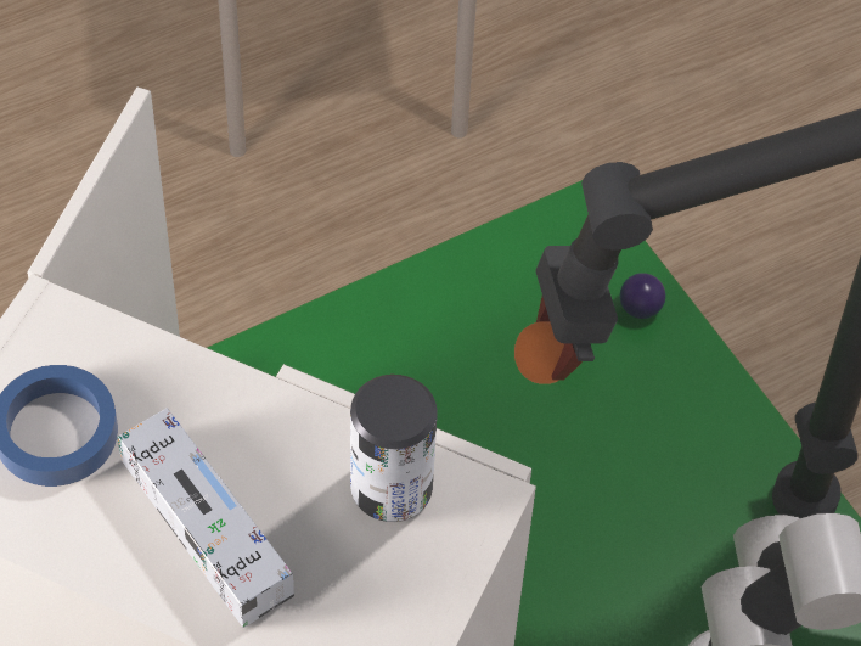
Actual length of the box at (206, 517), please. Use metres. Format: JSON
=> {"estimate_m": 0.19}
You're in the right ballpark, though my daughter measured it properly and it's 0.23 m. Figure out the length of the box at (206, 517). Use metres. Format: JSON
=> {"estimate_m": 0.23}
